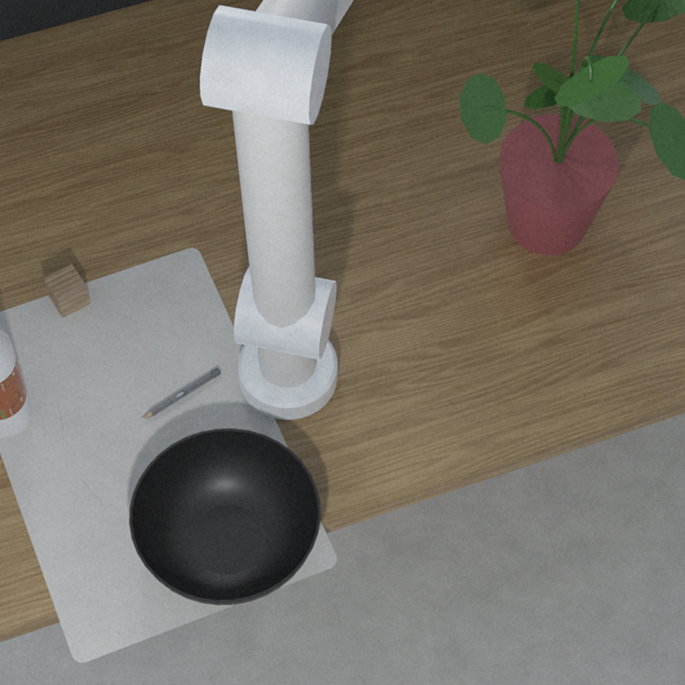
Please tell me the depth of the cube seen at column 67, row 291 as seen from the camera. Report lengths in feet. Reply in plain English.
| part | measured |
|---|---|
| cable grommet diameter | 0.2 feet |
Roughly 6.4 feet.

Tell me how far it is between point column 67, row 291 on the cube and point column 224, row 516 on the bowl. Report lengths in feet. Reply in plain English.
It's about 1.1 feet.

